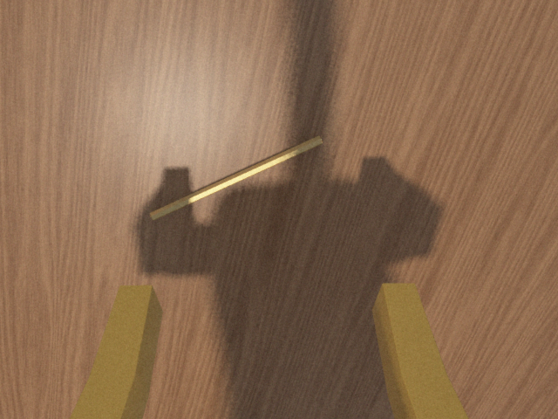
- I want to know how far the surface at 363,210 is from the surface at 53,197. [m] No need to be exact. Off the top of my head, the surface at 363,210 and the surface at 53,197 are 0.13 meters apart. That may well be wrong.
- approx. 0.14 meters
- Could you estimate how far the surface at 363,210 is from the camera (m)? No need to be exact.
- approx. 0.21 meters
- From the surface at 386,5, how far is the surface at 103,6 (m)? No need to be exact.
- approx. 0.11 meters
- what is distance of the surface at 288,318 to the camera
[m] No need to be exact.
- approx. 0.23 meters
